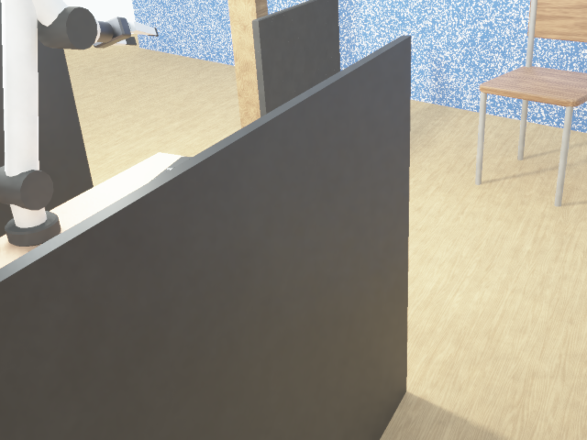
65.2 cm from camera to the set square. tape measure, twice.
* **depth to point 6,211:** 182 cm
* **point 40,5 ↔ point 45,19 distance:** 2.8 cm
